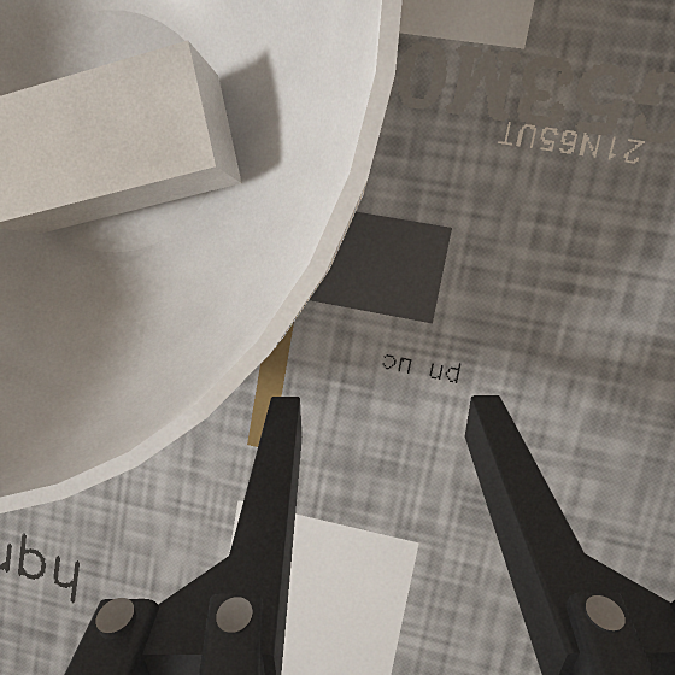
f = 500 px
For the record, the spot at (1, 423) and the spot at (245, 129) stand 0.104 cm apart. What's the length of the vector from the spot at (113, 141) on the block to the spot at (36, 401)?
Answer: ~0.072 meters
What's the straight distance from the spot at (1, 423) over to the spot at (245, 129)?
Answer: Roughly 0.104 meters. The 0.104 cm figure must have the wrong number or unit.
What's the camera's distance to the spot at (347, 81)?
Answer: ~0.112 meters
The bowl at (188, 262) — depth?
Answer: ~0.156 meters
